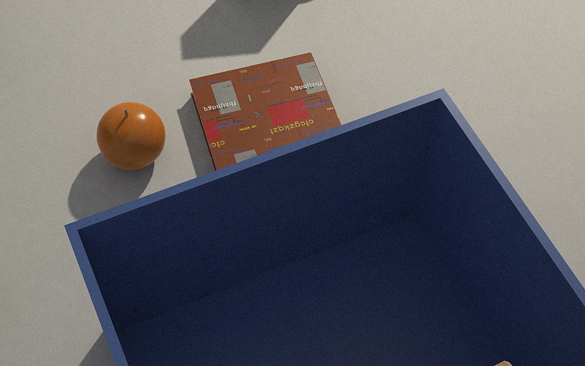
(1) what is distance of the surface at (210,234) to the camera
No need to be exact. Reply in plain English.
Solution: The depth of the surface at (210,234) is 0.72 m.
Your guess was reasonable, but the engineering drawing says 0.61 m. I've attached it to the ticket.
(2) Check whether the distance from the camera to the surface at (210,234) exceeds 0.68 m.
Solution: no
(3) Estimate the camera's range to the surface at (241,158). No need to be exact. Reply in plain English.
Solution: Measured from the camera, the surface at (241,158) is 0.73 m away.
